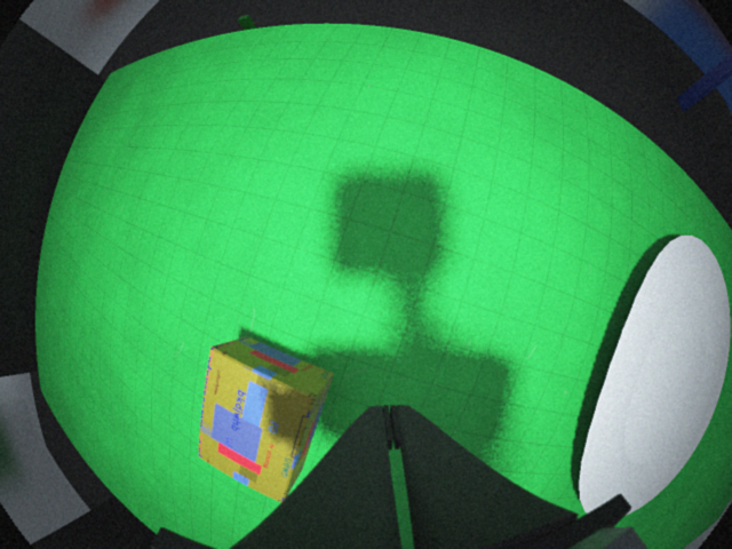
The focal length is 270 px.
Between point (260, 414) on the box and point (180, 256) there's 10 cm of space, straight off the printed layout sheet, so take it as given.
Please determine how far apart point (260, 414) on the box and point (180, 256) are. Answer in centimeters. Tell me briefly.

Straight line: 10 cm.

